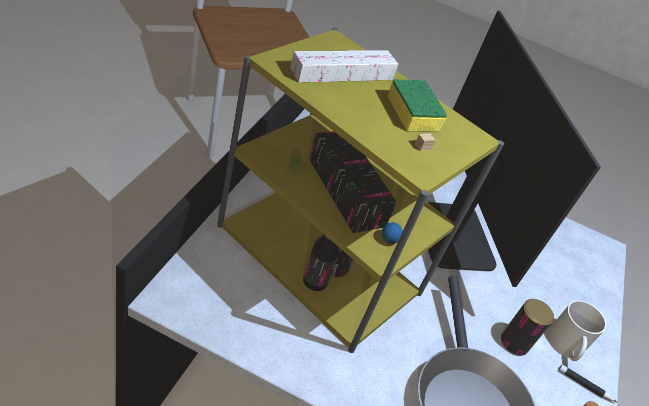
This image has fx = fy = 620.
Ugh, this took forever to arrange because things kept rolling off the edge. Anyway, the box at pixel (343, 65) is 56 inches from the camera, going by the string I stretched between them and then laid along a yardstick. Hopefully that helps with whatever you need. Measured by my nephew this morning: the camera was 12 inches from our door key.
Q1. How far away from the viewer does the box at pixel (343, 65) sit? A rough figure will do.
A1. 56 inches

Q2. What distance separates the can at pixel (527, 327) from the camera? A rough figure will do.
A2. 65 inches

